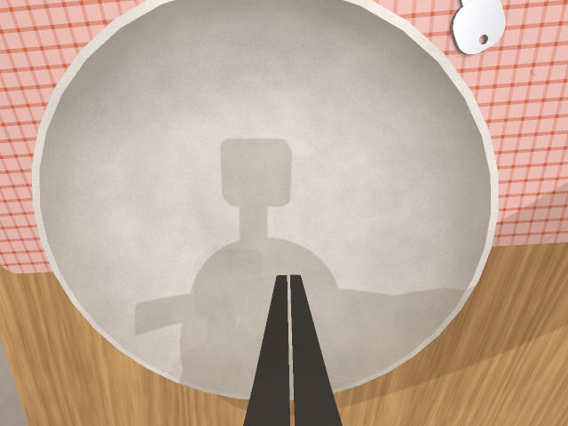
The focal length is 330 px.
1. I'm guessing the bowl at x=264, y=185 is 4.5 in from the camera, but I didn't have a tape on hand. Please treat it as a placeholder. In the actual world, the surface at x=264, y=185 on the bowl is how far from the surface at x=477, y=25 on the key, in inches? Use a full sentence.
The distance from the surface at x=264, y=185 on the bowl to the surface at x=477, y=25 on the key is 4.9 in.
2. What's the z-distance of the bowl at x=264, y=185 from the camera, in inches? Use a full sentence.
The range from the camera to the bowl at x=264, y=185 is 7.1 in.
